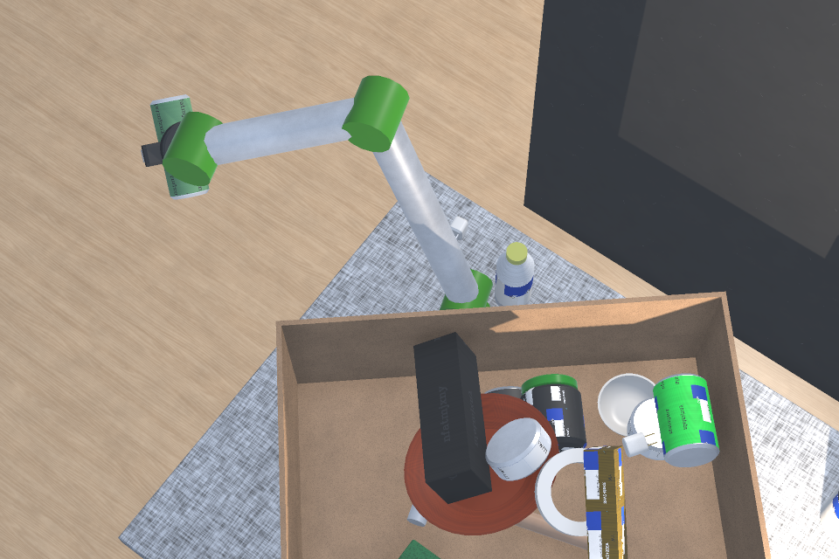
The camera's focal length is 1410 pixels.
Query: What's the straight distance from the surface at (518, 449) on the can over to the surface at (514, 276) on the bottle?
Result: 0.29 metres
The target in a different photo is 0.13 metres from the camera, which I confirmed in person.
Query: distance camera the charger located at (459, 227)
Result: 2.14 metres
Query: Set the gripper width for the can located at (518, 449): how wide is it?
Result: 0.08 metres
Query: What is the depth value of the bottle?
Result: 2.01 metres
